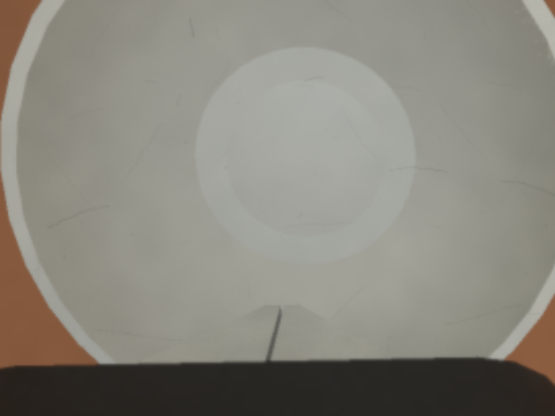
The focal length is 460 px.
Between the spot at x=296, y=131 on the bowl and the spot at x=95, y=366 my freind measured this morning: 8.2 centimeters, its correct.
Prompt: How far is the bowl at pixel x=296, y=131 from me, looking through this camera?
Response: ~12.9 centimeters

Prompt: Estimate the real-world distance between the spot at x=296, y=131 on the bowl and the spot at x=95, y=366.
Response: 8.2 centimeters

